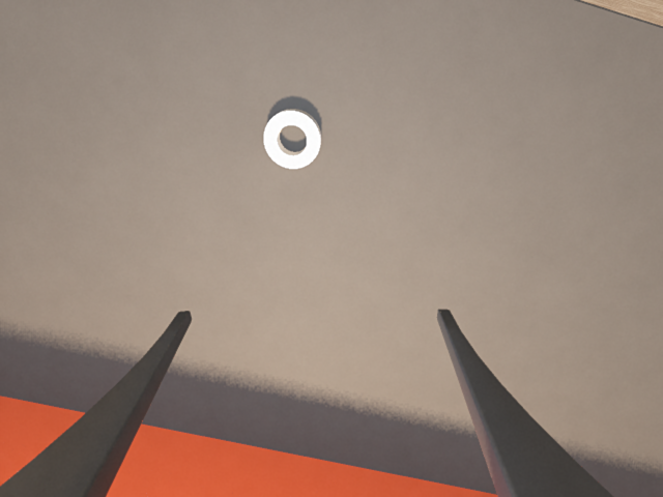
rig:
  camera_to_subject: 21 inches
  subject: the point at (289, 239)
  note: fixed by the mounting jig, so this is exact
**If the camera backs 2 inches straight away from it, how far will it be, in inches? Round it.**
23

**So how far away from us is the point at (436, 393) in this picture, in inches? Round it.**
26

